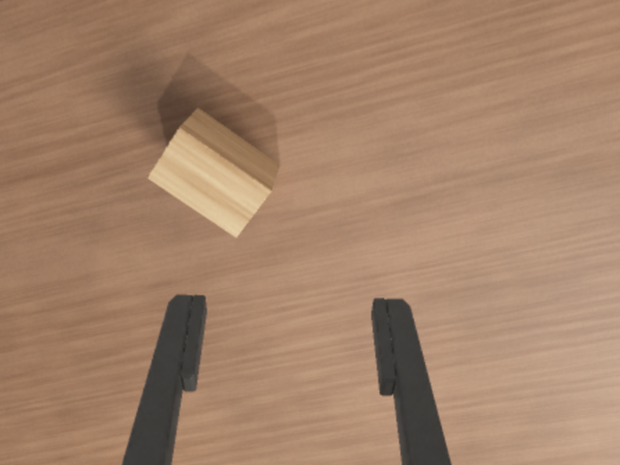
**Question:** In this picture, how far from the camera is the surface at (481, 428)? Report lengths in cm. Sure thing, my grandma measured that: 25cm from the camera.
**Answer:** 25 centimeters.

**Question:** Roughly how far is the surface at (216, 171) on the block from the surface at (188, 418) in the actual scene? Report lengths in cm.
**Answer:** 12.3 centimeters.

